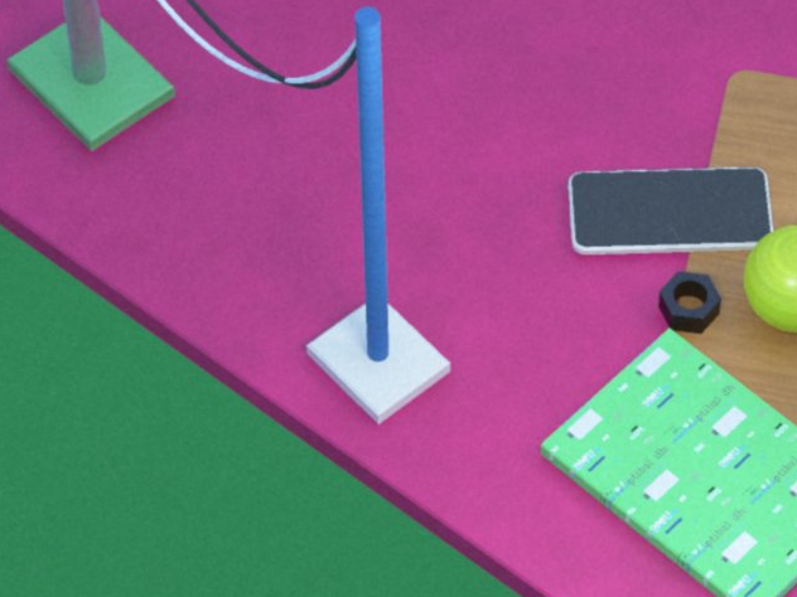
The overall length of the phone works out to 0.5 feet.
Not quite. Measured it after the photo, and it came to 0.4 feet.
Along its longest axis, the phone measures 0.4 feet.
